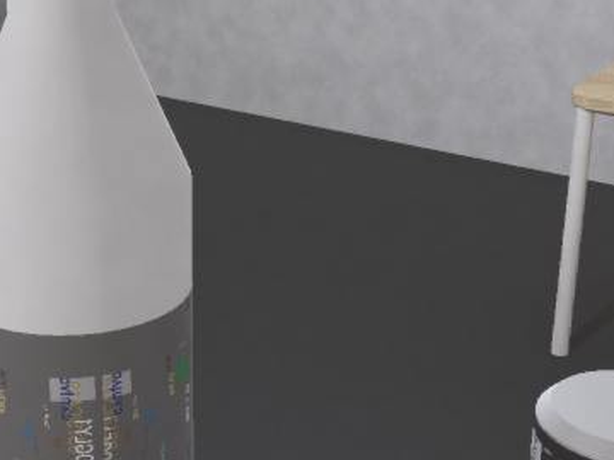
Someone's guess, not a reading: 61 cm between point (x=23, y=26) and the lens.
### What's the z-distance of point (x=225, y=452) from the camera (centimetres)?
approx. 199.8 cm

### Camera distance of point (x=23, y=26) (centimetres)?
approx. 38.5 cm

